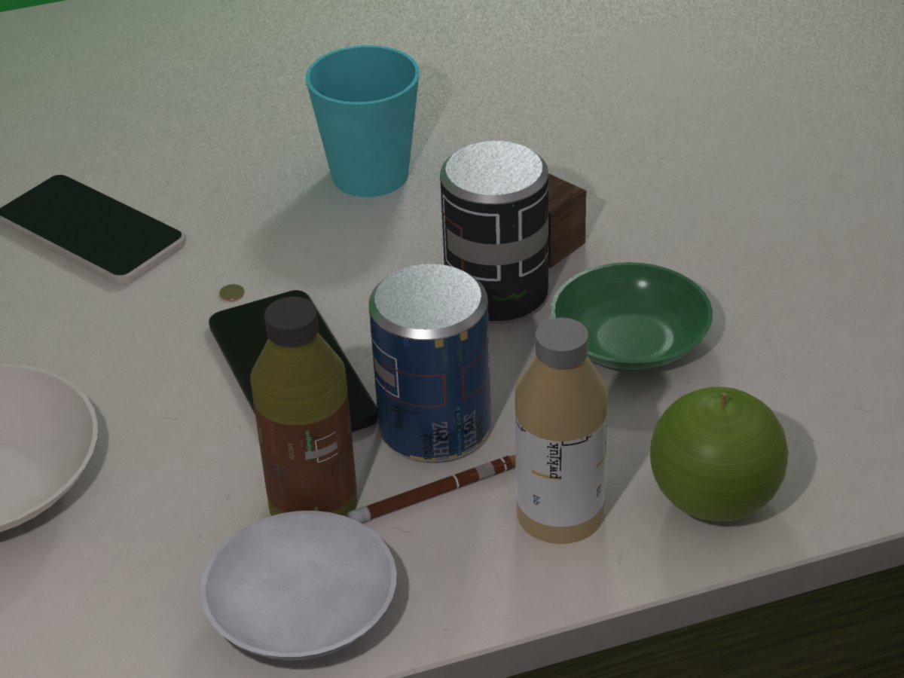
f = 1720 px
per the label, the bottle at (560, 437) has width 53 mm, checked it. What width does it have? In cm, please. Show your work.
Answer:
Real size ≈ 5.3 cm (your figure)
There's nothing to calculate: the width is 5.3 cm.
